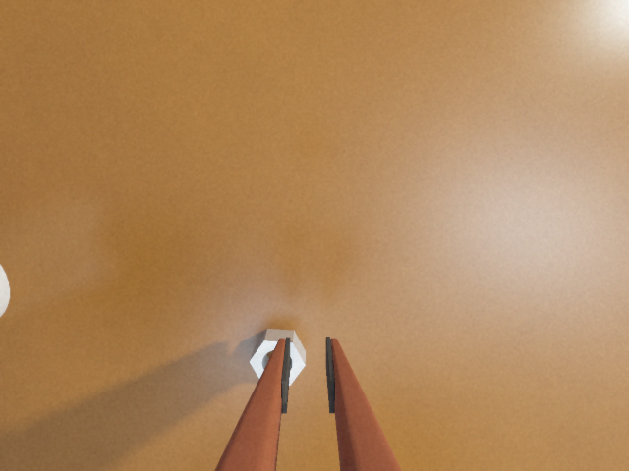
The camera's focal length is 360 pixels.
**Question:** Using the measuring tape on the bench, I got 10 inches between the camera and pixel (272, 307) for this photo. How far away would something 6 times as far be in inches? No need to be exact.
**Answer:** 60 inches

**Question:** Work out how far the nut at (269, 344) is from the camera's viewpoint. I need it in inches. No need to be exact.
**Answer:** ~10 inches

